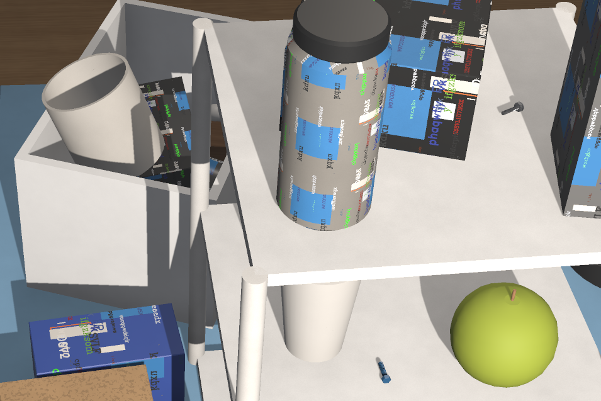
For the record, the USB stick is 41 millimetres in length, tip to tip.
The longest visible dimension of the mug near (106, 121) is 129 millimetres.
